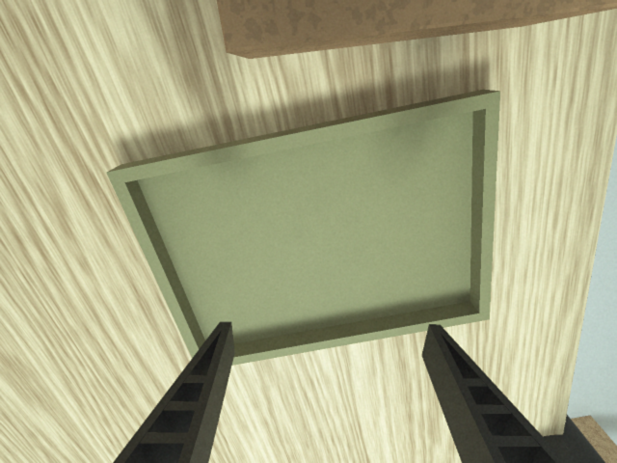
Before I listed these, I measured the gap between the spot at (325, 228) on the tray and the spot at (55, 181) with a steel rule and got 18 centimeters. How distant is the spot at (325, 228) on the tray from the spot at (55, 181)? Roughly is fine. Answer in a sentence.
It comes to 18 centimeters.

